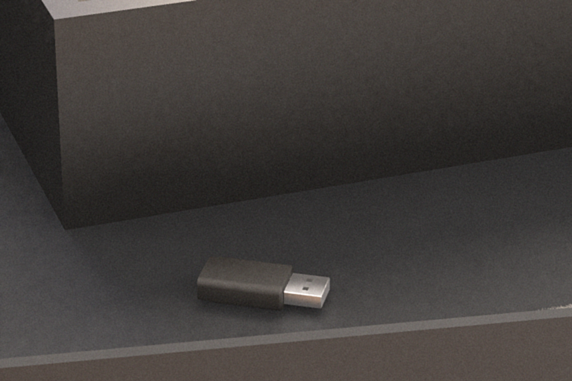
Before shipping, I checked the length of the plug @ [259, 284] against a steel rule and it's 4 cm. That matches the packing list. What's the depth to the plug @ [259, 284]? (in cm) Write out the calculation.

Actual span: about 4.0 cm (given)
Edge pixels: (198, 277), (327, 293)
Span in pixels = sqrt((327 - 198)^2 + (293 - 277)^2) = 130 px
Focal length: about 2340 px
Depth = focal length * actual span / span in pixels = 2340 * 4.0 / 130 = 72.0 cm
